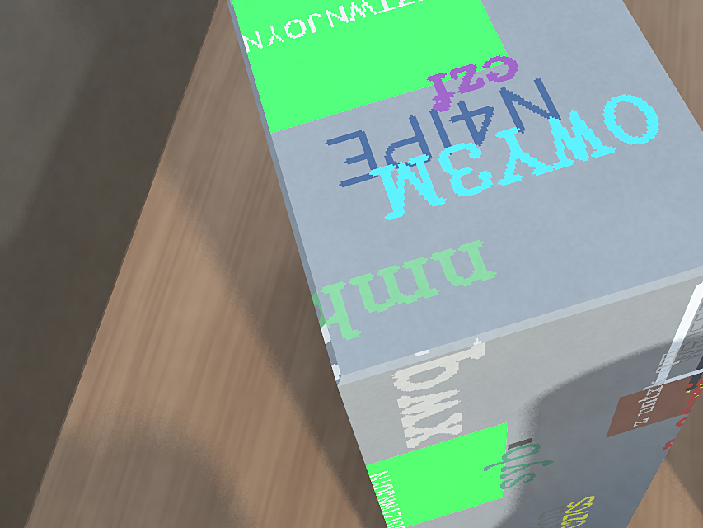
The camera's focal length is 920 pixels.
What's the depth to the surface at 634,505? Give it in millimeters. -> 205 millimetres
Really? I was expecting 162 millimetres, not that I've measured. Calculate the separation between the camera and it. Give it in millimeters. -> 205 millimetres
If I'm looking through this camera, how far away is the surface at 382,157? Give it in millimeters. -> 122 millimetres
